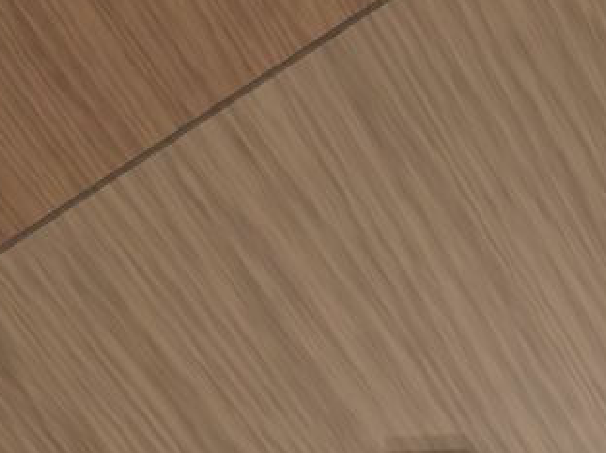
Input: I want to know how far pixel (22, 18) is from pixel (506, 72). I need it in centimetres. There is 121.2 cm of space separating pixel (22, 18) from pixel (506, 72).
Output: 121.2 cm
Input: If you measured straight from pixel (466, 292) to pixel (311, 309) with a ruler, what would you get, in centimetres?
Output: 8.2 cm
